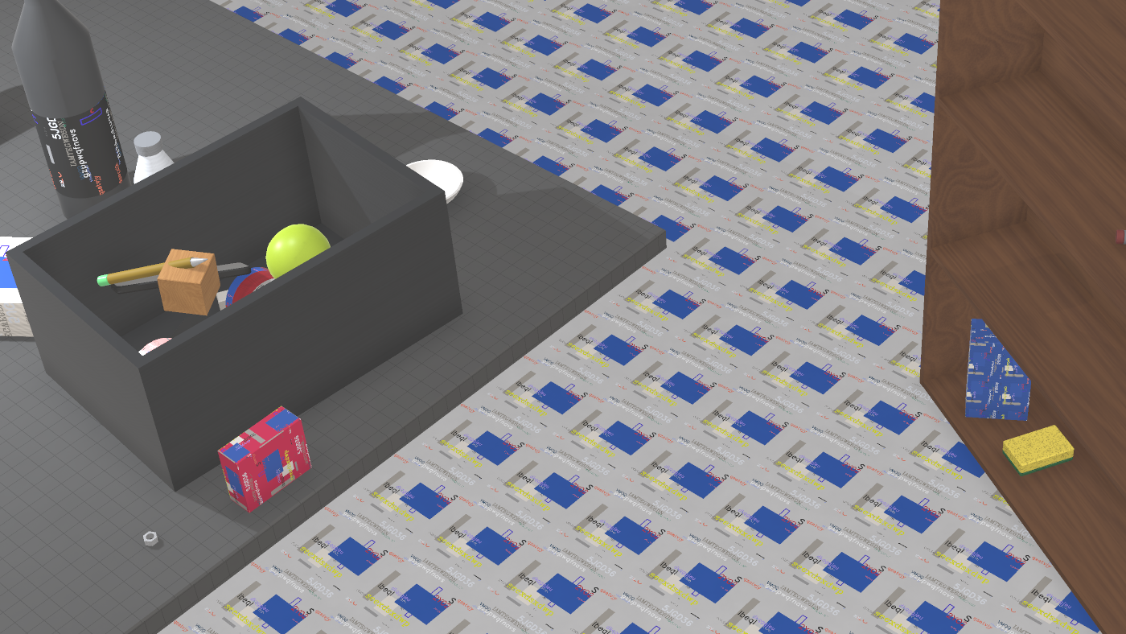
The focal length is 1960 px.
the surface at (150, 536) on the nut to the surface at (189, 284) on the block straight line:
0.26 m.
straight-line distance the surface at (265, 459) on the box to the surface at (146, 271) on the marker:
0.25 m.
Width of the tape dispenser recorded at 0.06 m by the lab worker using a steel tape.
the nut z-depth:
1.95 m.
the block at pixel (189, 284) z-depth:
2.01 m.
